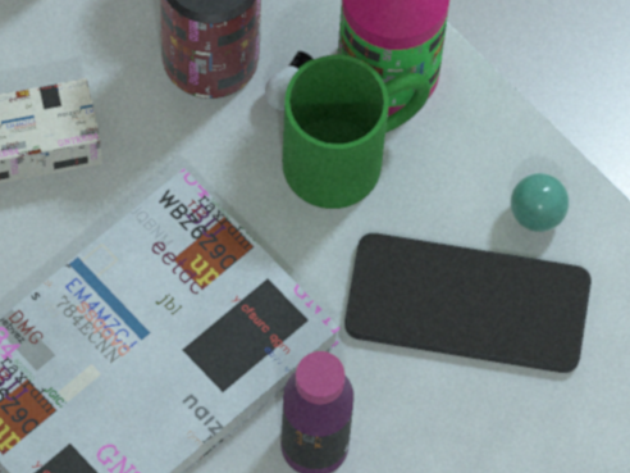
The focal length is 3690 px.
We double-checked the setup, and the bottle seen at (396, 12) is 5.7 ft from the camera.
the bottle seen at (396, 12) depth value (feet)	5.7
